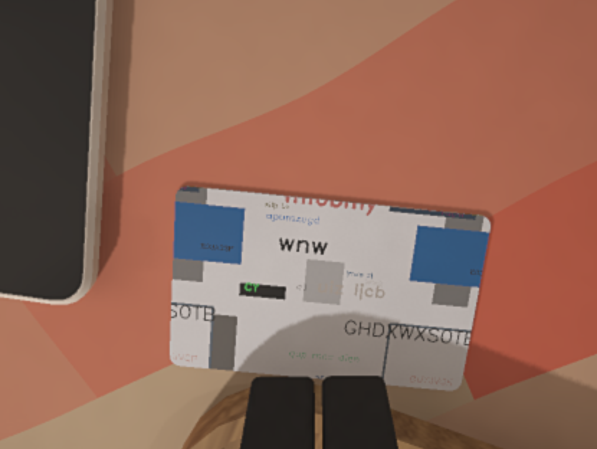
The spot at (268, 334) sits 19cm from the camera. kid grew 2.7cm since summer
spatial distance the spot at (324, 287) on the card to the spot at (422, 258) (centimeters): 2.9
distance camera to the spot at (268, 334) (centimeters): 19
